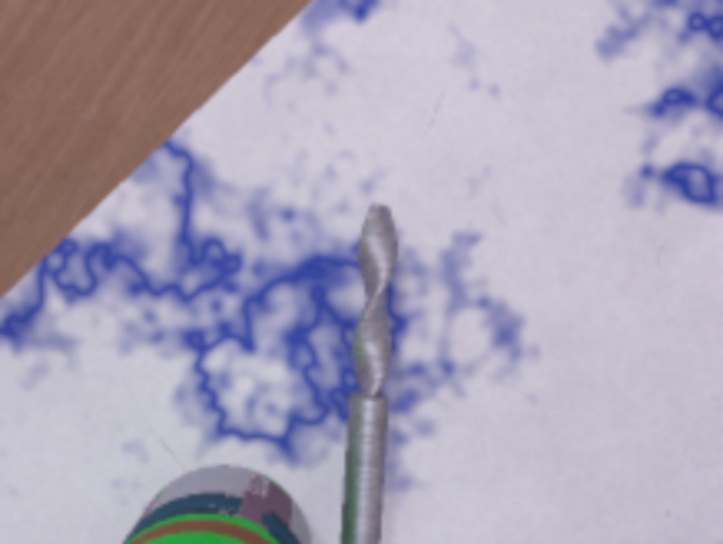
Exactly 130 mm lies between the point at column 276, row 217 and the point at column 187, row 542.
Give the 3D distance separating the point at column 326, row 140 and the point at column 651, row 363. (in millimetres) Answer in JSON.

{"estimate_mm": 119}

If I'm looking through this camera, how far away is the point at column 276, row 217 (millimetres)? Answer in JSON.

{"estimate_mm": 342}

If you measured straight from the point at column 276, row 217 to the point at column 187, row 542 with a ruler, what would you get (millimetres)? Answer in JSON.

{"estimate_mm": 130}

